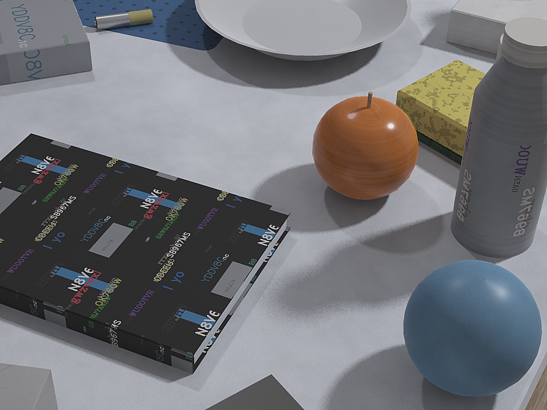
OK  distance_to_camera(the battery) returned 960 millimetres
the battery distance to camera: 960 millimetres.
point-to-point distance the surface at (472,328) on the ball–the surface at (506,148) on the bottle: 148 millimetres.
